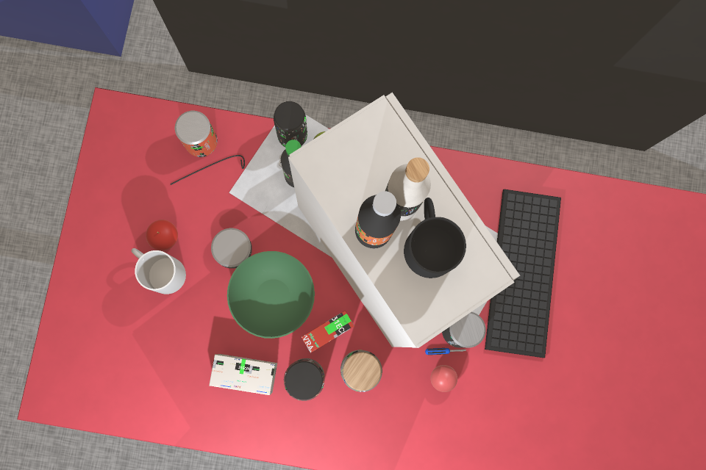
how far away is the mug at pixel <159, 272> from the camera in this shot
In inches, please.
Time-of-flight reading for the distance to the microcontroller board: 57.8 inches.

62.4

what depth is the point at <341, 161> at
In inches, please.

46.9

